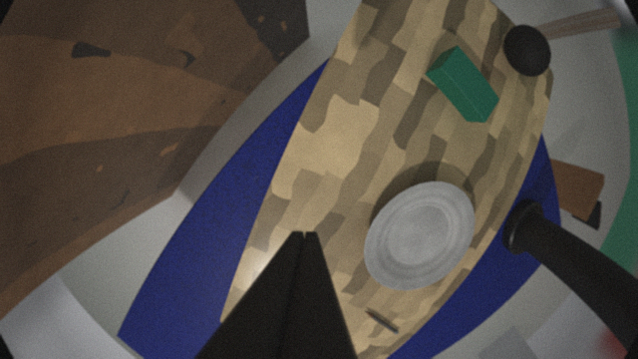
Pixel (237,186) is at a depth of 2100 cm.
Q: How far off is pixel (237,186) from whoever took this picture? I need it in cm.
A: I think there's been a mix-up: it looks like 22.6 cm, not 2100 cm.
